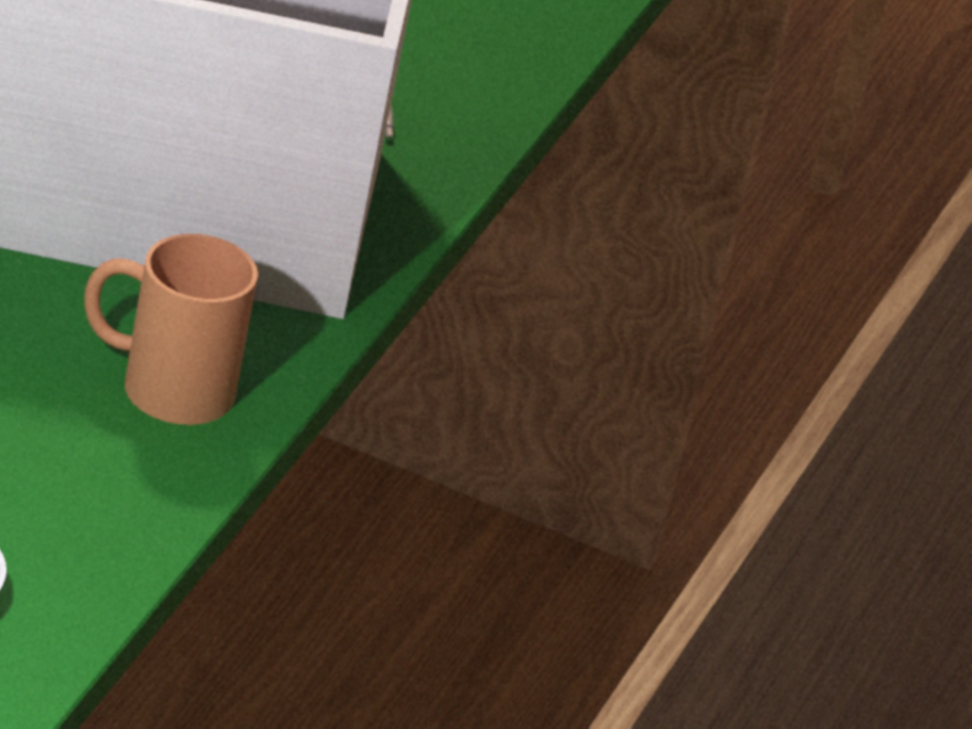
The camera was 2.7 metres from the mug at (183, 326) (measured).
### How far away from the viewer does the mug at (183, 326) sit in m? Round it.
2.7 metres.

